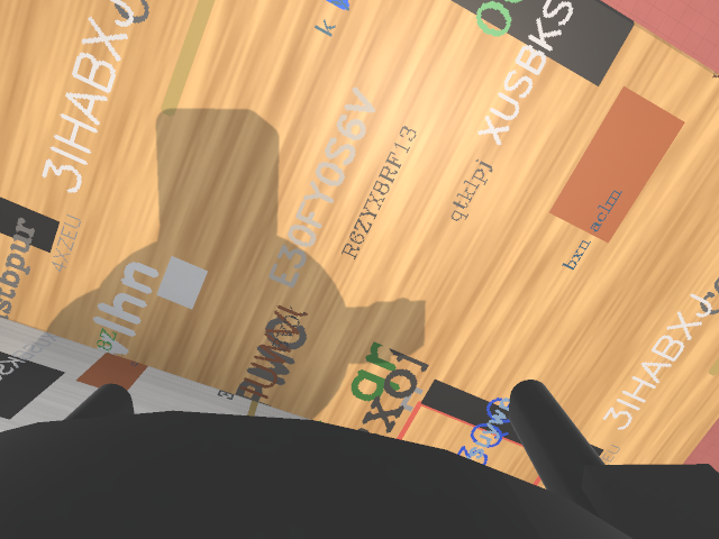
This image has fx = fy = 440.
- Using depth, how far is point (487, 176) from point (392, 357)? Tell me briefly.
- Somewhere around 3.3 inches.
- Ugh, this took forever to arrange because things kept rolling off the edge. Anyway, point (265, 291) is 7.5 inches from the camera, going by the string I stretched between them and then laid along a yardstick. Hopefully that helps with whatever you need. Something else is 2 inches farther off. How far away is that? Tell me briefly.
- It works out to 9.5 inches.
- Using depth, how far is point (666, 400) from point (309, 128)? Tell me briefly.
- I get 8.4 inches.
